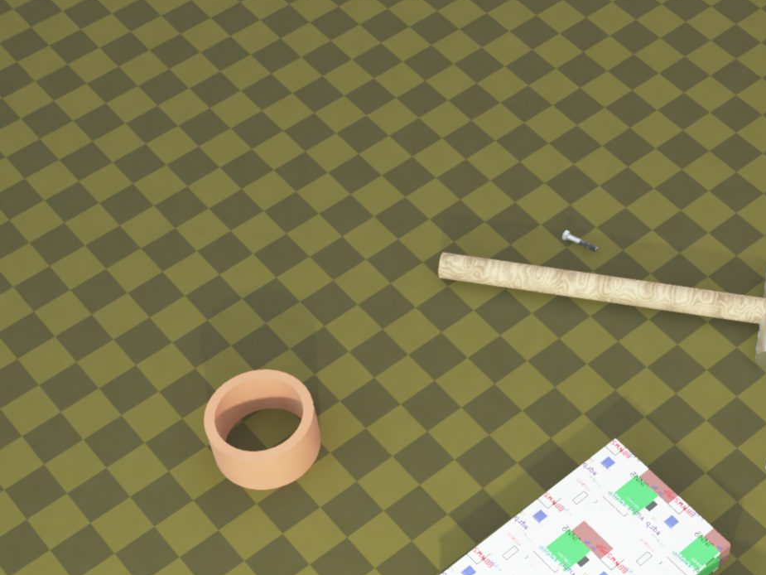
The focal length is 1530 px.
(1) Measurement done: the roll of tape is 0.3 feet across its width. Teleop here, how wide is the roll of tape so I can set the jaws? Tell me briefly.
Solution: From what you told me, 0.3 feet.
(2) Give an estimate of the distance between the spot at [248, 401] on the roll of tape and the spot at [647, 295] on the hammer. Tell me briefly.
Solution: It comes to 1.2 feet.
